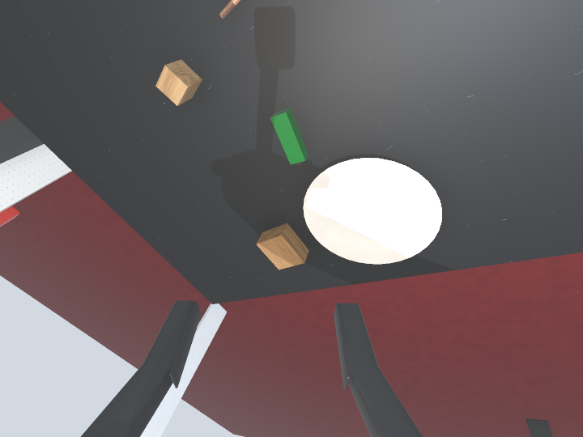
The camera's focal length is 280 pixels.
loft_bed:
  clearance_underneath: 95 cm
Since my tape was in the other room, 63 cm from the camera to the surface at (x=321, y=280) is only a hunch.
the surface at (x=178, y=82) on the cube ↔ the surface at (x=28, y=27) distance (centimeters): 24
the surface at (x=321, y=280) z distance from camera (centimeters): 52
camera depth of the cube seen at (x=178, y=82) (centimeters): 32
